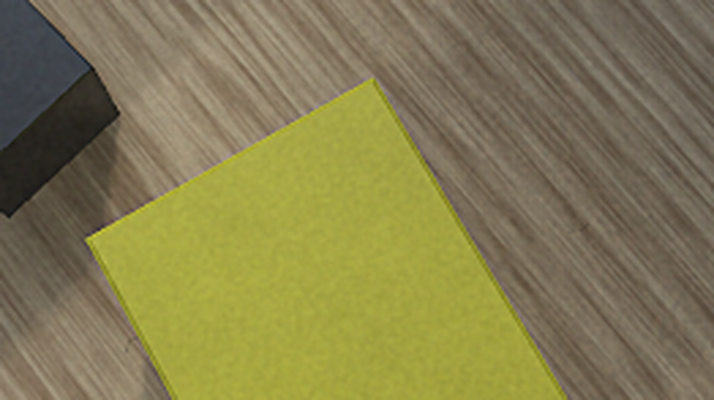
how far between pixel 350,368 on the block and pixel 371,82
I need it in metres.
~0.033 metres

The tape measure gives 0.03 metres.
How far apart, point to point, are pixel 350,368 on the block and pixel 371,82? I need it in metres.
0.03 metres

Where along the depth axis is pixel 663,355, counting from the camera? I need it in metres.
~0.188 metres

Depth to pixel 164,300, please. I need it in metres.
~0.135 metres

